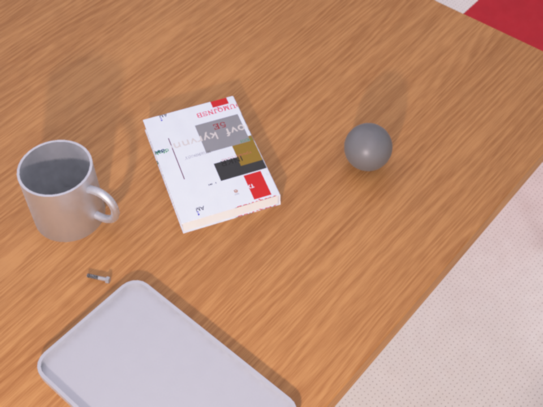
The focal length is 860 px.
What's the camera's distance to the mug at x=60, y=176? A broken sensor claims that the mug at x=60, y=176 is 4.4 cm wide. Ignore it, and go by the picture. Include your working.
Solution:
Real span ≈ 8.8 cm
Edges: (29, 208), (95, 173)
Span in pixels = √((95 - 29)² + (208 - 173)²) = 75 px
Depth = focal length × real span / span in pixels = 860 × 8.8 / 75 = 100.9 cm
